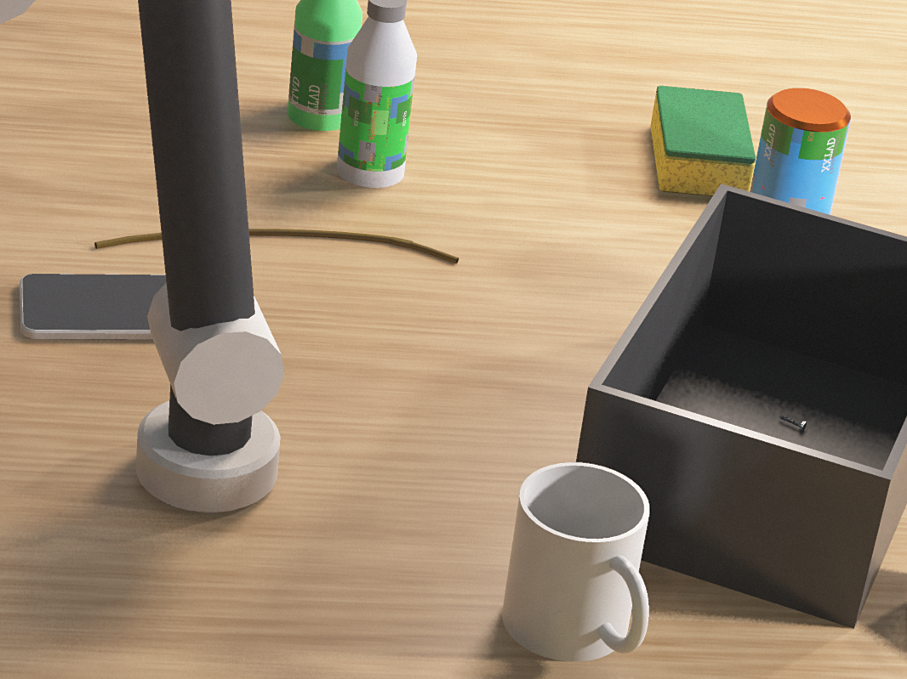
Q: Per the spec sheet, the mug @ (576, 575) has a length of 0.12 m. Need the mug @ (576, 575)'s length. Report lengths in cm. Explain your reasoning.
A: Actual size = 12.0 cm (given)
There's nothing to calculate: the length is 12.0 cm.
